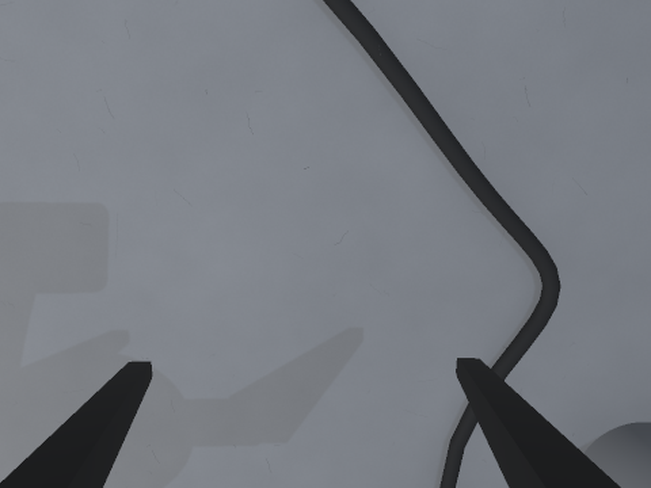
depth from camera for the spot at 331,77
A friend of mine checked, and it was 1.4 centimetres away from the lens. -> It looks closer to 18.7 centimetres, so I'd double-check that 1.4 centimetres.
